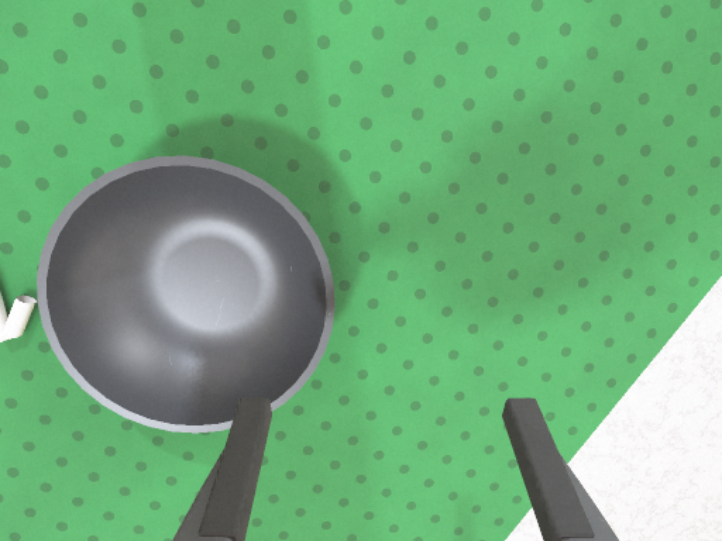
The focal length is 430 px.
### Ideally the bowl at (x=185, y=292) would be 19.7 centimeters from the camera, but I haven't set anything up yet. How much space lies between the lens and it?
Close to 17.4 centimeters.

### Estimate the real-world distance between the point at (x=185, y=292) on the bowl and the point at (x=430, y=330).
10.5 centimeters

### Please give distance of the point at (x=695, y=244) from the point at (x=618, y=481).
Around 117.2 centimeters, point to point.

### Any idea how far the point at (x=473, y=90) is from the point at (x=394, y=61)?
approx 3.4 centimeters

